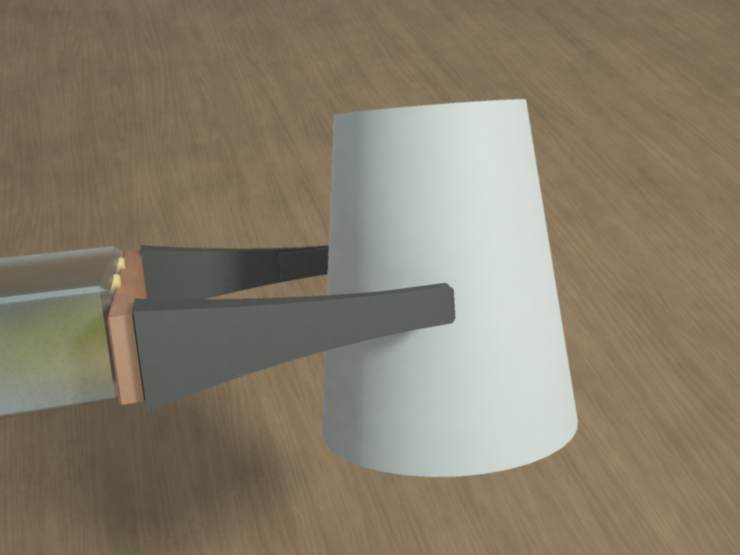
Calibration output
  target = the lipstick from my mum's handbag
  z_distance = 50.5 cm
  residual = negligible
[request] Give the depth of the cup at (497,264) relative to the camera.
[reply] ~22.2 cm
